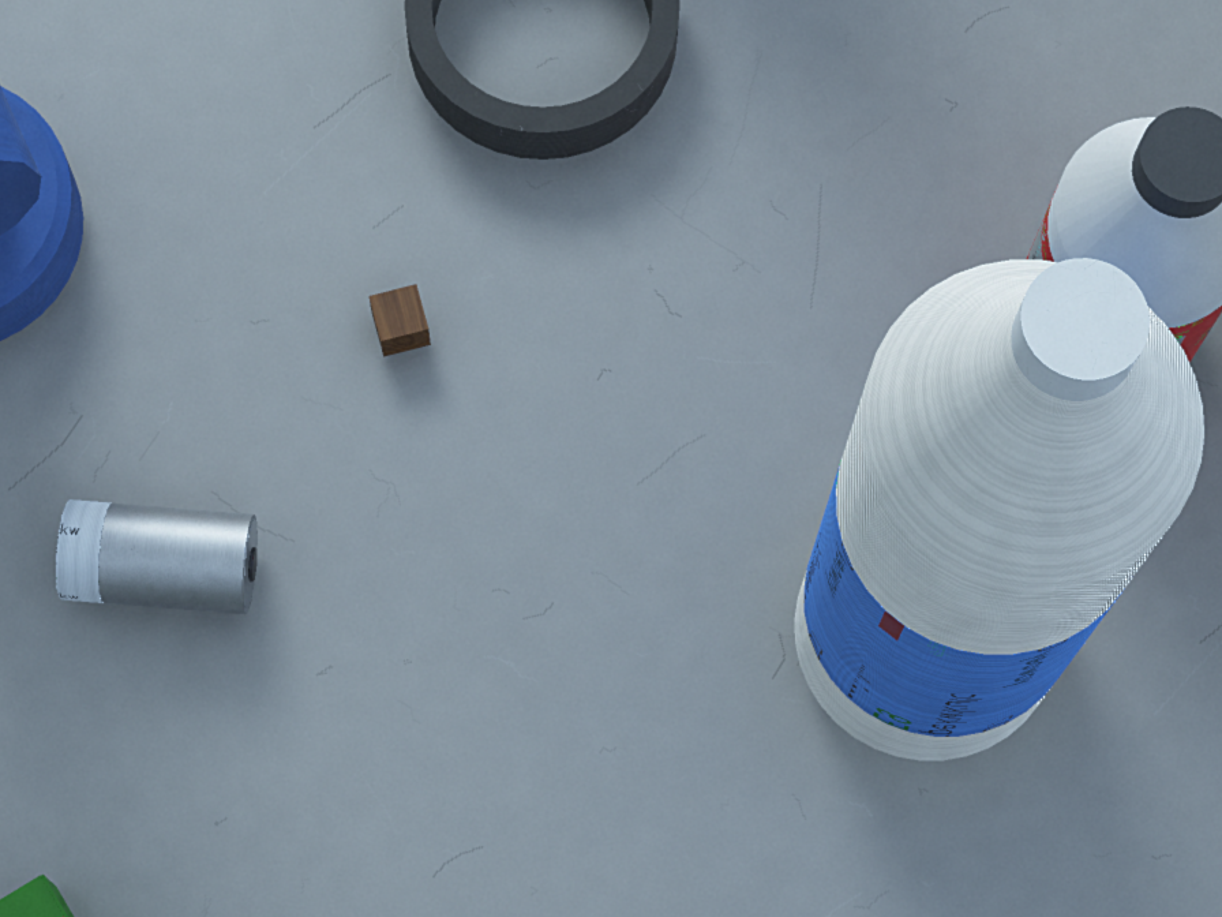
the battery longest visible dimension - 64 millimeters.
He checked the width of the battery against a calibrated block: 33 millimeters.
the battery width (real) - 33 millimeters.
